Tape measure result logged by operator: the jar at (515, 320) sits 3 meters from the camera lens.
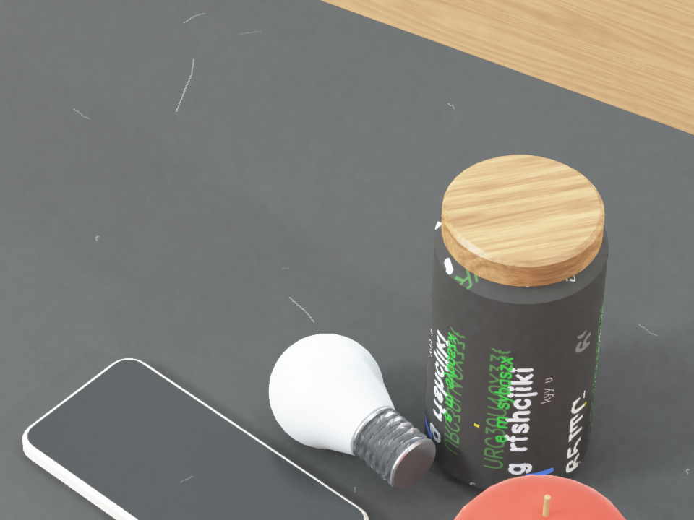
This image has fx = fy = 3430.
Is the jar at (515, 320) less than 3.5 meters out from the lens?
yes
